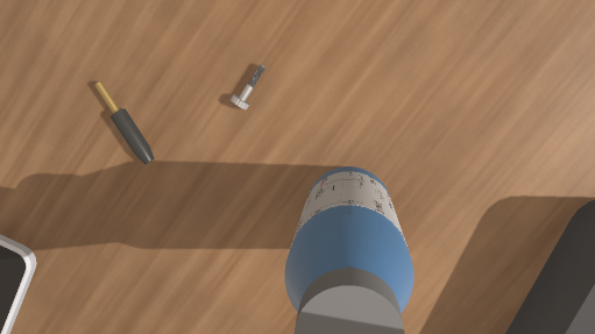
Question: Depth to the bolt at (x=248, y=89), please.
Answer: 0.27 m.

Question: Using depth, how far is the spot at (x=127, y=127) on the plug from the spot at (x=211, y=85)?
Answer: 0.05 m.

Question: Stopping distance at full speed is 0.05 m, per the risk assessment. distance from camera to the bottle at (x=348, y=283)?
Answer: 0.14 m.

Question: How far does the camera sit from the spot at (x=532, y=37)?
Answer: 0.25 m.

